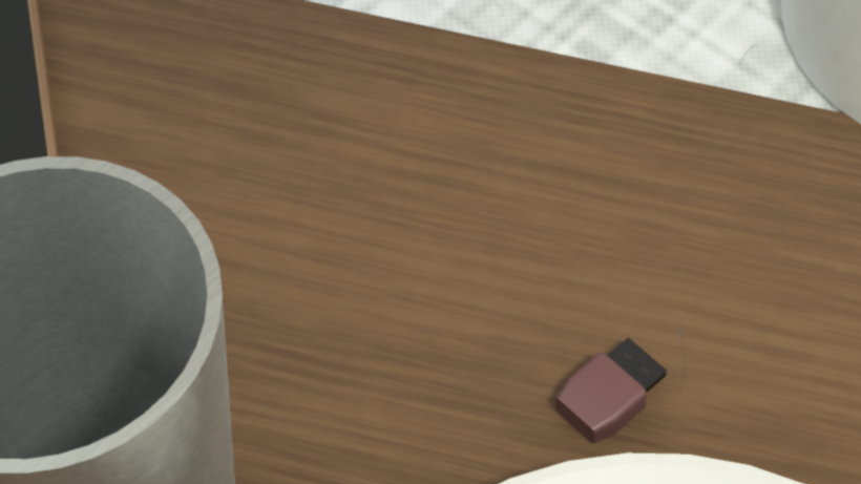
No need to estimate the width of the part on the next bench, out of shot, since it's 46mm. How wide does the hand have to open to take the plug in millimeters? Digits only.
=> 18
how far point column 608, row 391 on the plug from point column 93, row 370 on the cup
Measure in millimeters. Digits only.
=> 128
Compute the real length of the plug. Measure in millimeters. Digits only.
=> 28
